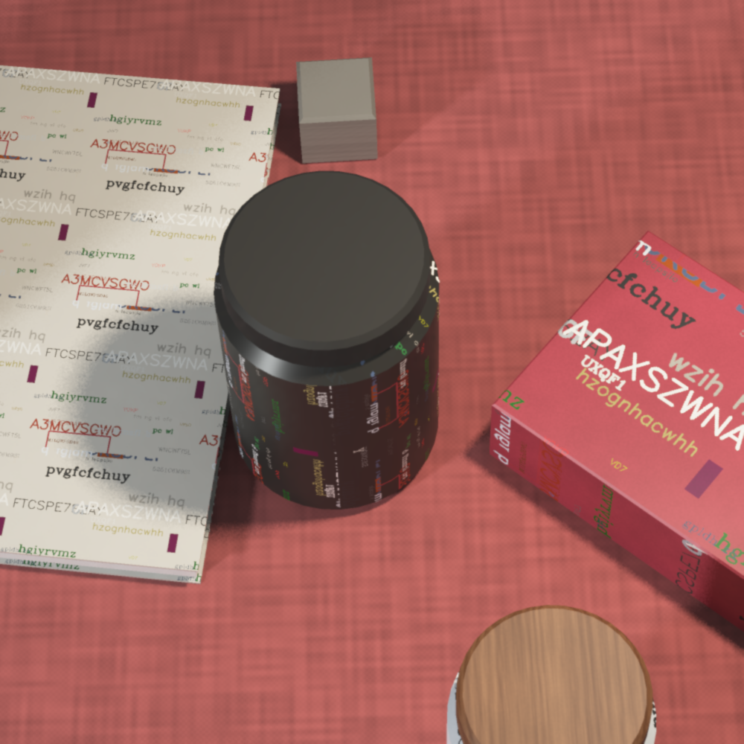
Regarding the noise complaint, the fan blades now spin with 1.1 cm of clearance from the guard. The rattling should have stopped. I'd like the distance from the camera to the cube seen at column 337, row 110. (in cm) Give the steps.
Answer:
True size ~ 2.9 cm
Edges: (299, 112), (375, 108)
Size in pixels = sqrt((375 - 299)**2 + (112 - 108)**2) = 76 px
Focal length ~ 2330 px
Distance from the camera = focal length * true size / size in pixels = 2330 * 2.9 / 76 = 88.9 cm
